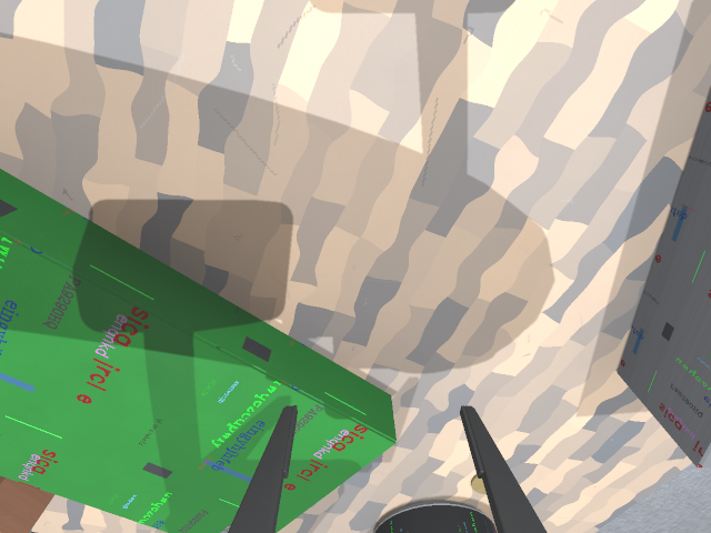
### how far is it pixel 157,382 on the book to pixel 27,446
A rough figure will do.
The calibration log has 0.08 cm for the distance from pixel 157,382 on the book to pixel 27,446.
It looks closer to 0.08 metres, so I'd double-check that 0.08 cm.

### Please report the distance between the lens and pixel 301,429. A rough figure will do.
0.17 metres.

